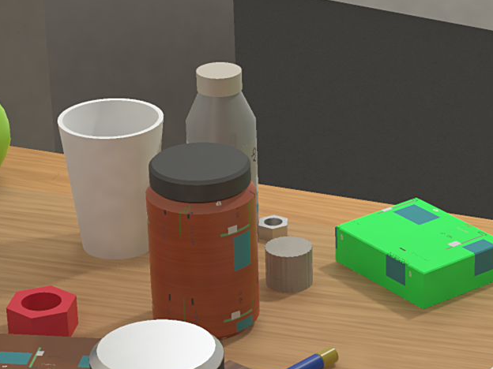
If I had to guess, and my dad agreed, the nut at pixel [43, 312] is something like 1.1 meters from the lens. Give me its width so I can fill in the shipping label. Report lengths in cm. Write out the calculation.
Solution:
Depth: about 125.2 cm
Opposite edges: (6, 311), (77, 311)
Size in pixels = 77 - 6 = 71 px
Focal length: about 2030 px
Actual size = depth * size in pixels / focal length = 125.2 * 71 / 2030 = 4.4 cm
